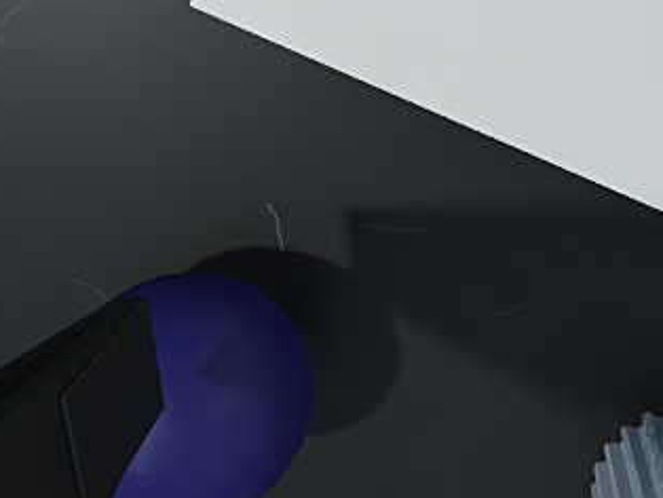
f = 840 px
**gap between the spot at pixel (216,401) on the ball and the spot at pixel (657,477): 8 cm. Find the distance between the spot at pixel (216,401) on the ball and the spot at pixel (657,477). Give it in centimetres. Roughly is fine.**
8

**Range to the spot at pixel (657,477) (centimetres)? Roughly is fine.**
15

